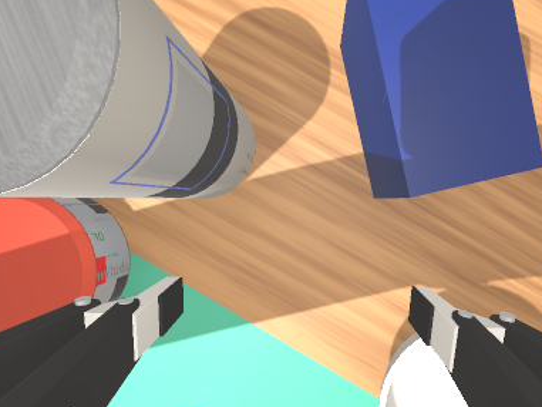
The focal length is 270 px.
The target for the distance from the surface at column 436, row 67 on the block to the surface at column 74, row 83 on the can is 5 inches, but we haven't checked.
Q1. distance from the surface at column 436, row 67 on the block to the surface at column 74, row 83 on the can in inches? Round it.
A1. 4

